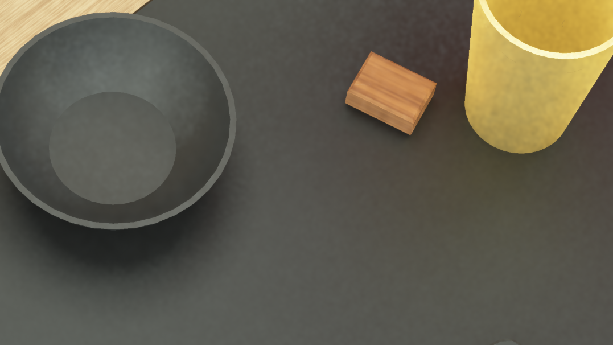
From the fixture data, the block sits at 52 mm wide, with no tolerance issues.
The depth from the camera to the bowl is 1644 mm.
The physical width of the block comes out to 52 mm.
